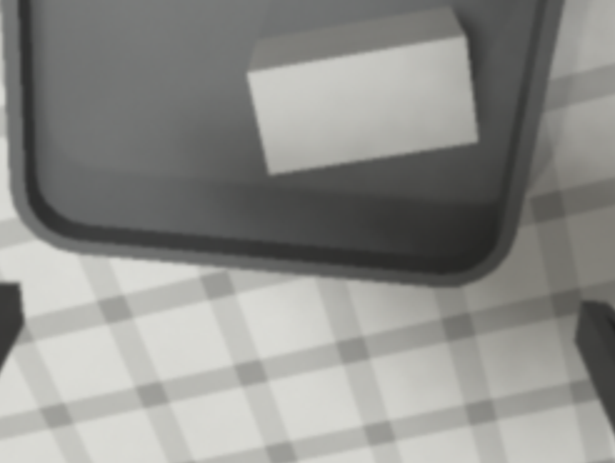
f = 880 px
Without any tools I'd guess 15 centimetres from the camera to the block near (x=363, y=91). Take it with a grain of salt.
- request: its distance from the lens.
19.2 centimetres

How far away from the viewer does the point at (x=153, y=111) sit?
22.5 centimetres

